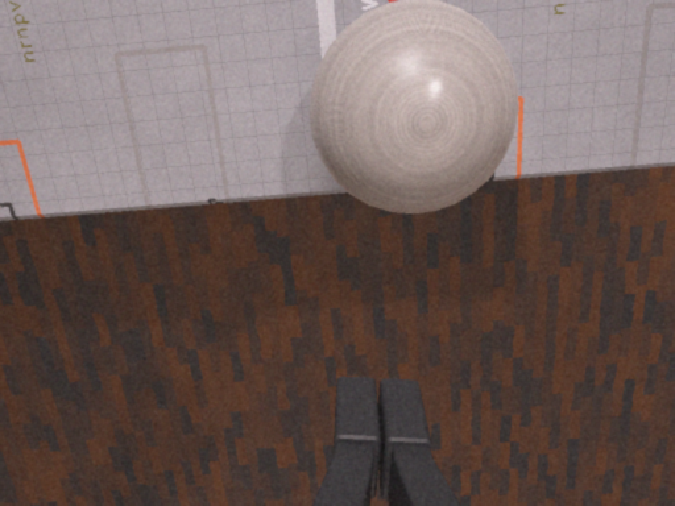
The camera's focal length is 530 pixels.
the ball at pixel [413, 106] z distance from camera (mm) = 143
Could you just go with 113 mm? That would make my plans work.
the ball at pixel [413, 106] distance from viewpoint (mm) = 143
